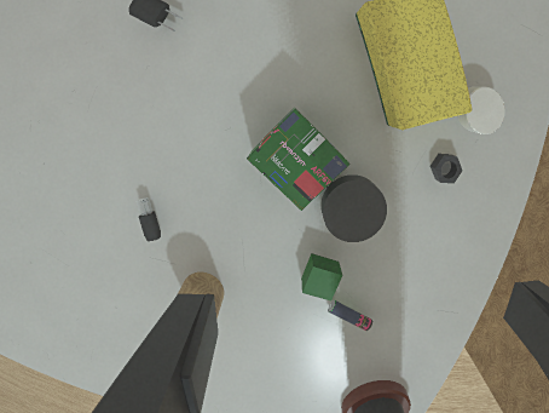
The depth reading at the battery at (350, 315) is 0.357 m.
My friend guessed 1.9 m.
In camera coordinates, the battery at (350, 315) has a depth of 0.357 m.
